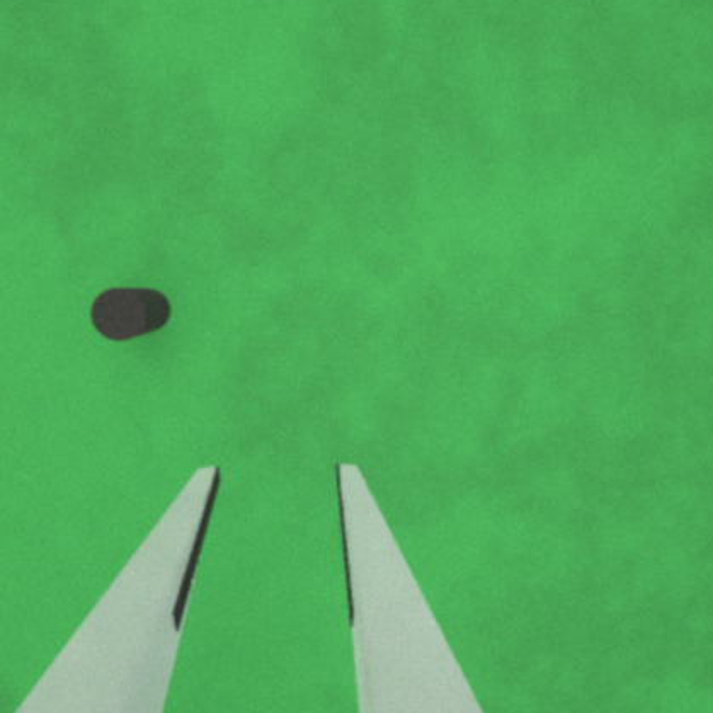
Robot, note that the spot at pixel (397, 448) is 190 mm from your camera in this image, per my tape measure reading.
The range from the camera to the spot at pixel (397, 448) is 190 mm.
